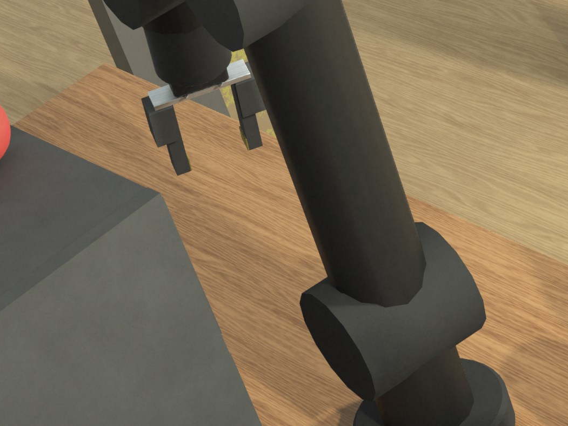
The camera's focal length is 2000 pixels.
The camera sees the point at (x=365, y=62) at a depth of 13.3 feet.
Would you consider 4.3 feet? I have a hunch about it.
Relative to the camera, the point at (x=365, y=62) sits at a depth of 13.3 feet.
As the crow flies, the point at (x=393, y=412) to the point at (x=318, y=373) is 0.7 feet.
